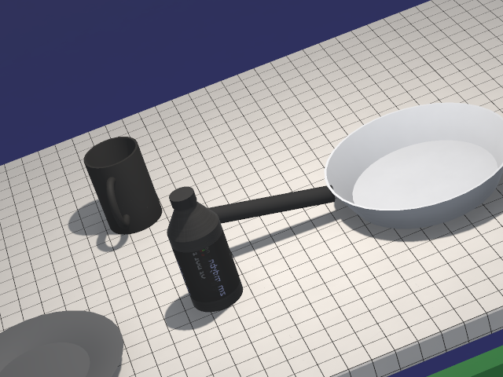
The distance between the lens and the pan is 1.82 m.
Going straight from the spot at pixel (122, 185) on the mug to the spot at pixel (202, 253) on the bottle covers 0.24 m.
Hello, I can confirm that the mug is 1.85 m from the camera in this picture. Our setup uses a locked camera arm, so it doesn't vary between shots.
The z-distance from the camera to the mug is 1.85 m.
